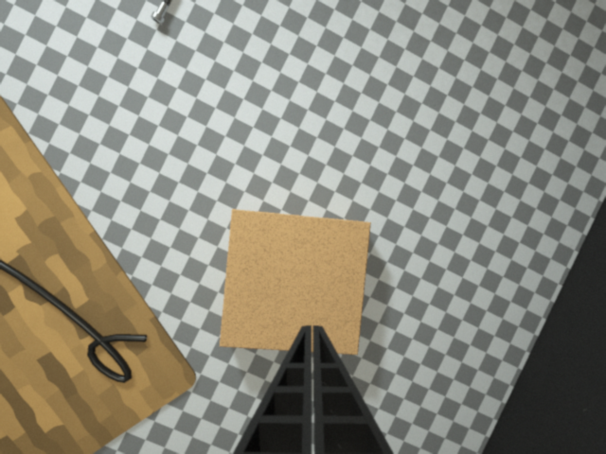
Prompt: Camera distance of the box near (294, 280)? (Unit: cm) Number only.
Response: 24.7

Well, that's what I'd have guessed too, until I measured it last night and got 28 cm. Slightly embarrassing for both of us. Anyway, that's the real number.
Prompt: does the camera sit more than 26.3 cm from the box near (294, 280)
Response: Yes

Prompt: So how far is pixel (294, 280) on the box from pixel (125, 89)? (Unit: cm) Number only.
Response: 22.3

